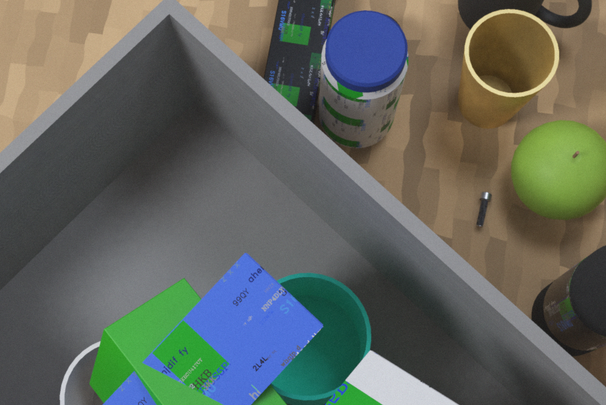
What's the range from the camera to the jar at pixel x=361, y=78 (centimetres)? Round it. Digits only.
69
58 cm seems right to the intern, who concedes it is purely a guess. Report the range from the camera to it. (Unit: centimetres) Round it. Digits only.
69
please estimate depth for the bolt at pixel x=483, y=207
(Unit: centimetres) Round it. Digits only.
80
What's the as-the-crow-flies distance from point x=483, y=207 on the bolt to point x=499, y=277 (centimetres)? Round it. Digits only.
6
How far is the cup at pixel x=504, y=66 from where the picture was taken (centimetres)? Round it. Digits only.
82
